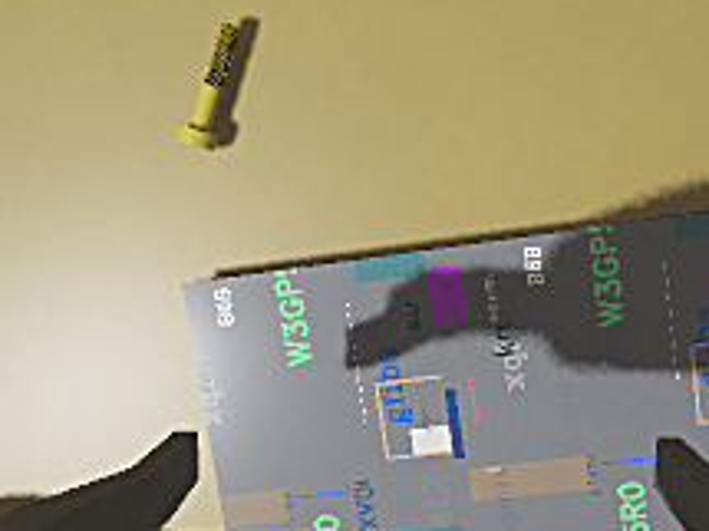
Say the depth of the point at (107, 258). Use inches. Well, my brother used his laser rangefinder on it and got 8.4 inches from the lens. 8.4 inches
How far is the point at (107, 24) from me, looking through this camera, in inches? 8.1 inches
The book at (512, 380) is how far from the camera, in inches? 7.3 inches
